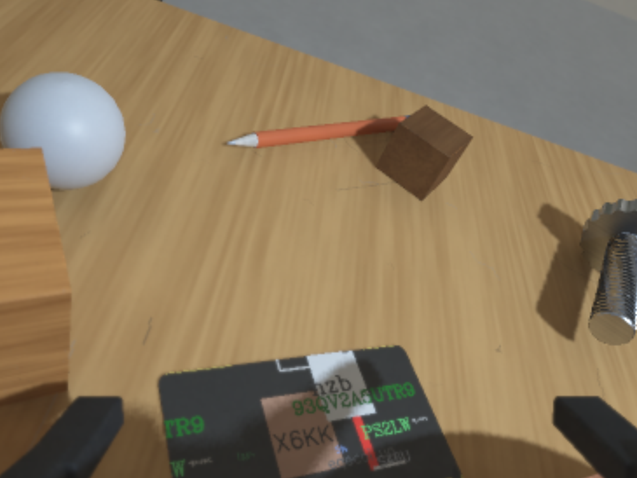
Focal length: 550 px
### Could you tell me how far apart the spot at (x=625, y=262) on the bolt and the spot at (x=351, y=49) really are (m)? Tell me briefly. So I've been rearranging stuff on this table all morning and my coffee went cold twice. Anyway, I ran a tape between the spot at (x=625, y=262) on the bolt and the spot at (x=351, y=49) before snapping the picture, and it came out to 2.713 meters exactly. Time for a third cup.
From what you told me, 2.713 meters.

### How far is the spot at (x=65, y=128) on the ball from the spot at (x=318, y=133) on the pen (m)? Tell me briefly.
Straight line: 0.143 meters.

